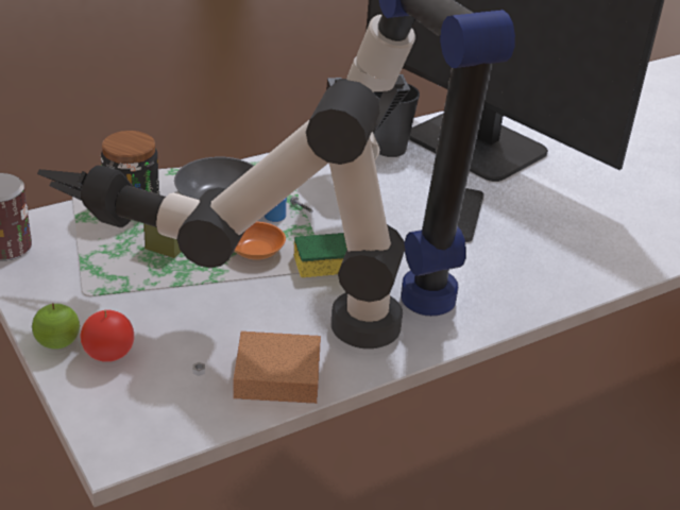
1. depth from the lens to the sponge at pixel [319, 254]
5ft
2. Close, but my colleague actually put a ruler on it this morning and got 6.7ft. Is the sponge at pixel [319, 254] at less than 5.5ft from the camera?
No
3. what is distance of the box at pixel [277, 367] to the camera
5.8ft
